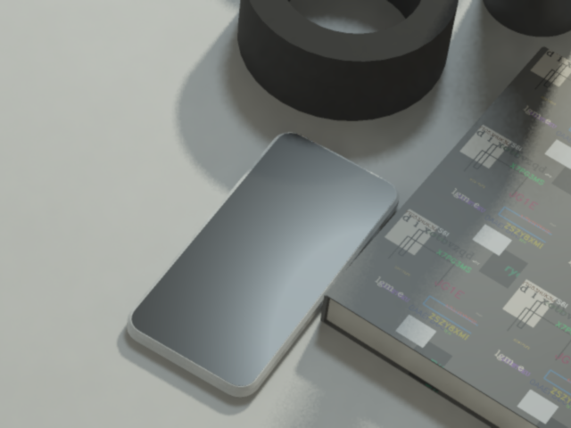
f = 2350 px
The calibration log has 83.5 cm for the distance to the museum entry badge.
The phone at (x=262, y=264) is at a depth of 115.2 cm.
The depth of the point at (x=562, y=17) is 125.6 cm.
